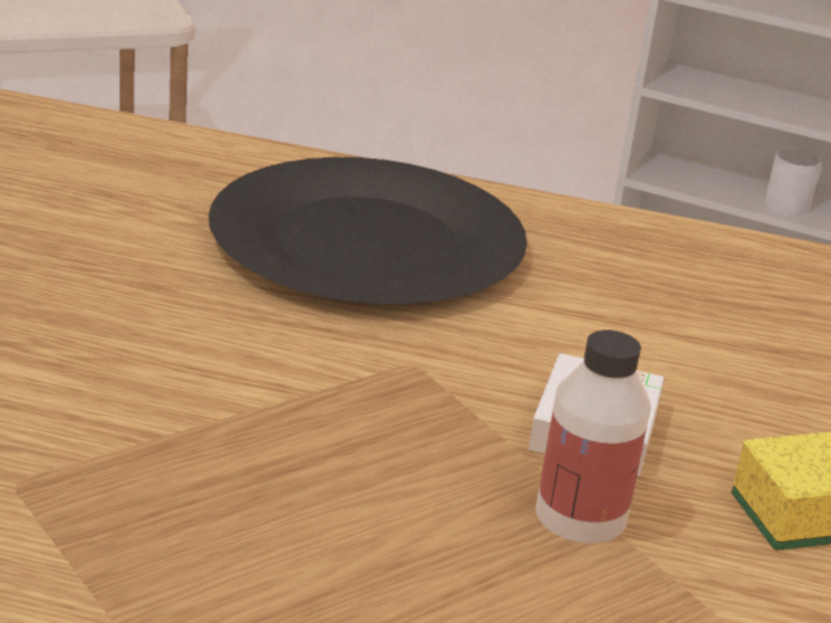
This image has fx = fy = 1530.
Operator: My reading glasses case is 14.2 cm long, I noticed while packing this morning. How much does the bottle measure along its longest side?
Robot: 12.4 cm
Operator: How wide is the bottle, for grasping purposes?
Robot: 5.3 cm
